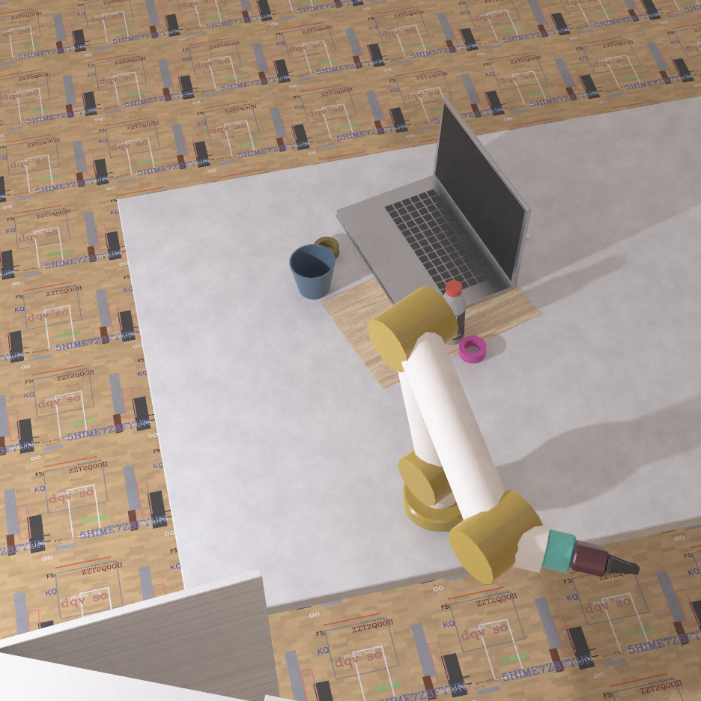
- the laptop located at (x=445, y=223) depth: 3.1 m.
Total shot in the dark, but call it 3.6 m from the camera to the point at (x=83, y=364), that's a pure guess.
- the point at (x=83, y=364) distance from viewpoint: 3.7 m.
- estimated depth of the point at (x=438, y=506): 2.6 m.
